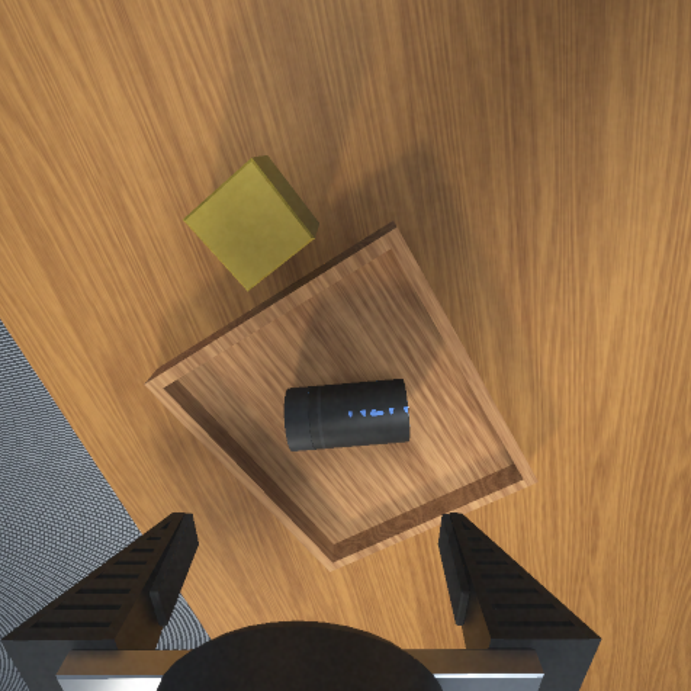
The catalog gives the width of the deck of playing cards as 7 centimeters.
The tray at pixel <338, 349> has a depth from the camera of 22 centimeters.
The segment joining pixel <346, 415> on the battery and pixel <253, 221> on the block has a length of 10 centimeters.
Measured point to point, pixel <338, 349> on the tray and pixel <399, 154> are 10 centimeters apart.
